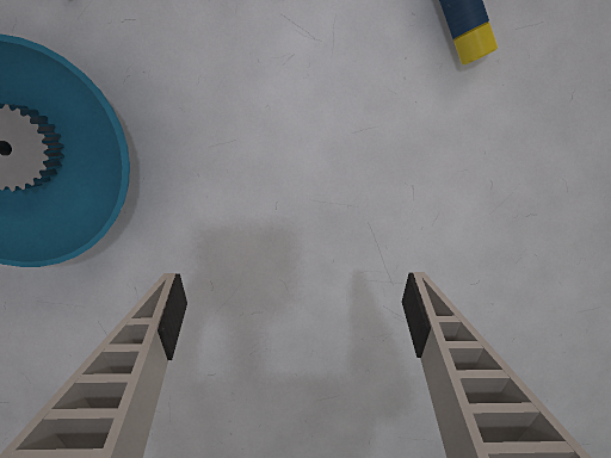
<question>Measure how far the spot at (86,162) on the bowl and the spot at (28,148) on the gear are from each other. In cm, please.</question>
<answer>The direct distance between the spot at (86,162) on the bowl and the spot at (28,148) on the gear works out to 2.7 cm.</answer>
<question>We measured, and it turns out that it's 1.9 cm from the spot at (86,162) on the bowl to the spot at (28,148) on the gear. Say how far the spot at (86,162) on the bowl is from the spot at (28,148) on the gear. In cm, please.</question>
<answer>The segment joining the spot at (86,162) on the bowl and the spot at (28,148) on the gear has a length of 1.9 cm.</answer>
